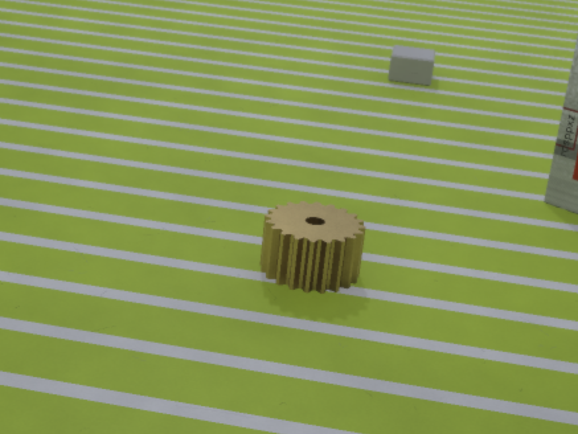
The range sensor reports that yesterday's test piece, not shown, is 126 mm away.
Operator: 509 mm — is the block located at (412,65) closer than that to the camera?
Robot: Nope.
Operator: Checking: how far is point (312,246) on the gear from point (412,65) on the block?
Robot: The distance is about 277 mm.
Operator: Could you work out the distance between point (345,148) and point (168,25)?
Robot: Approximately 230 mm.
